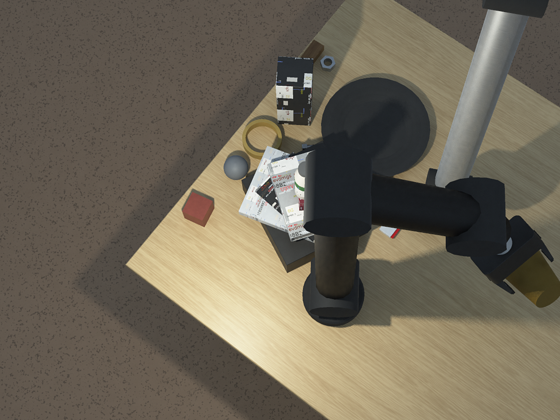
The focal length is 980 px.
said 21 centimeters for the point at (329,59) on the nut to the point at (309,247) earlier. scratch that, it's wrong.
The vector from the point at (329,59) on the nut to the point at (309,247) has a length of 49 centimeters.
